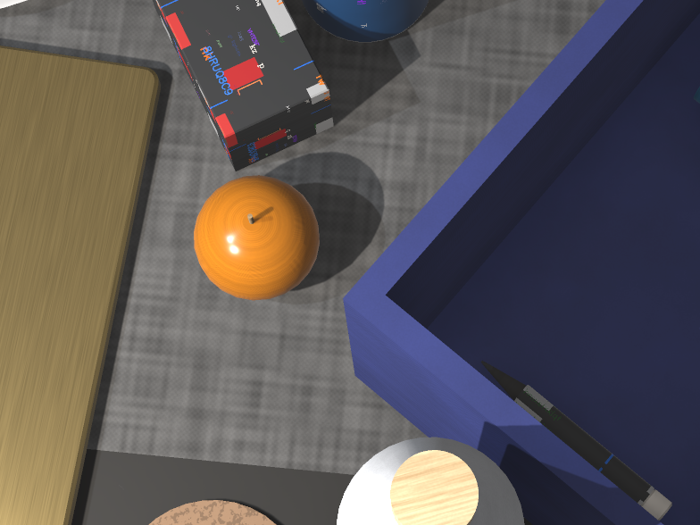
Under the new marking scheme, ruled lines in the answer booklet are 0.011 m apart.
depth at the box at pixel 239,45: 0.895 m.
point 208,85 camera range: 0.89 m.
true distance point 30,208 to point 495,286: 0.248 m.
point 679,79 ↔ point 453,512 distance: 0.422 m.
